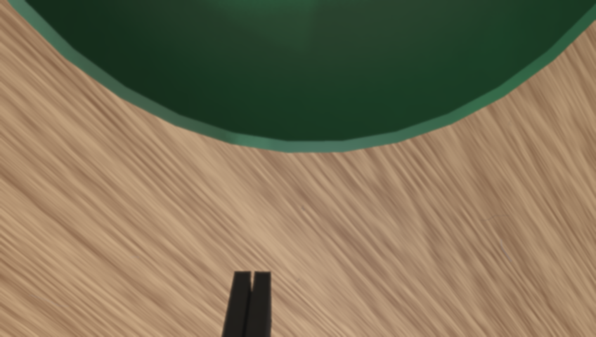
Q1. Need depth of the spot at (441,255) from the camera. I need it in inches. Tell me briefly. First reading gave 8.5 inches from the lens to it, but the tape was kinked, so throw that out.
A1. About 7.4 inches.

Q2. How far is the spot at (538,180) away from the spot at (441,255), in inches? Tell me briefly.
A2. About 1.8 inches apart.

